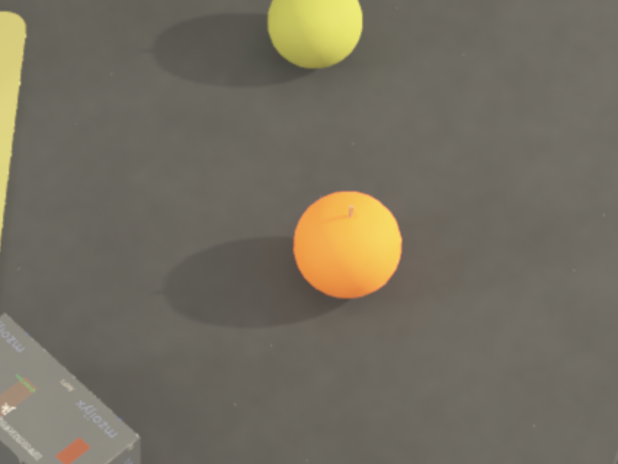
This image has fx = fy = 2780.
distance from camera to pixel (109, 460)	1.6 m
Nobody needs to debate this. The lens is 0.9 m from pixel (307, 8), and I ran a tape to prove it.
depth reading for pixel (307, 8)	0.9 m
